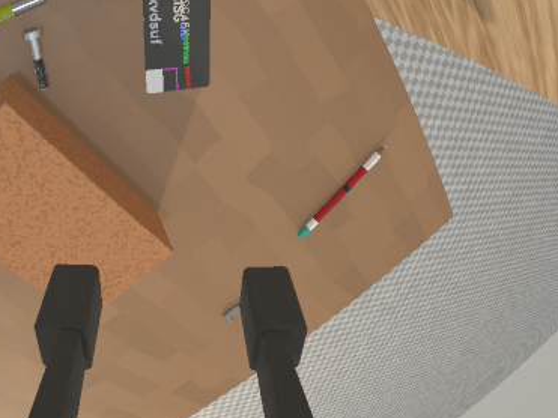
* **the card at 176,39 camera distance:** 14.2 in
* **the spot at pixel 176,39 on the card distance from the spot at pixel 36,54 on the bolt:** 4.3 in
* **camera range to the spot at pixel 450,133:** 70 in
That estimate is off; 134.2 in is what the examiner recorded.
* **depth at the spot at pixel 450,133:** 134.2 in
